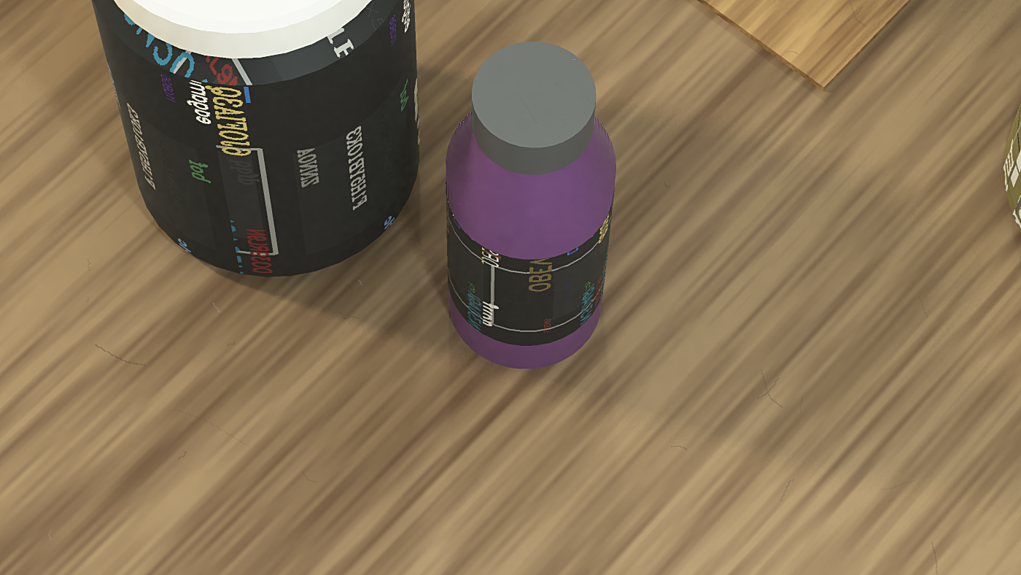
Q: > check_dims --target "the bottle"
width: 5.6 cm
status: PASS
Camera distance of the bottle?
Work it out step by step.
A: Real size ≈ 5.6 cm (from the question)
Edges: (446, 205), (612, 205)
Apparent size = 612 - 446 = 166 px
Focal length ≈ 2400 px
Distance from the camera = focal length * real size / apparent size = 2400 * 5.6 / 166 = 81.0 cm
